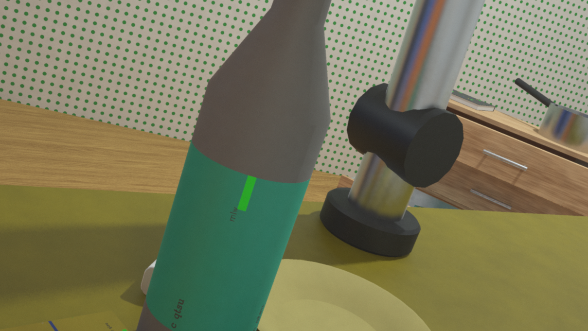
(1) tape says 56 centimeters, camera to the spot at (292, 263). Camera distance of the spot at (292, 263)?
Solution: 56 centimeters.
